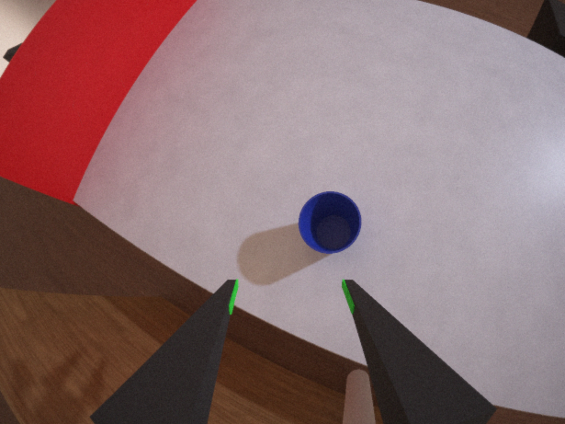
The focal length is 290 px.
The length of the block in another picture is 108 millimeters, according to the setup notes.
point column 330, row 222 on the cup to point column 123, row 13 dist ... 789 millimeters
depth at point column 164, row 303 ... 1218 millimeters
